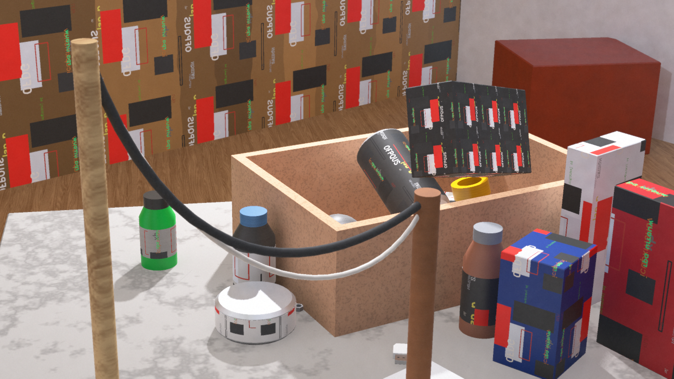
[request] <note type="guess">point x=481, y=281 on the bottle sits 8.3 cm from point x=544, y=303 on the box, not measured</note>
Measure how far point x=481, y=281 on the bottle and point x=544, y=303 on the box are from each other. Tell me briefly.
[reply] Approximately 9.3 cm.
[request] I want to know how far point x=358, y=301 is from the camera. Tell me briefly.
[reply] 110.2 cm from the camera.
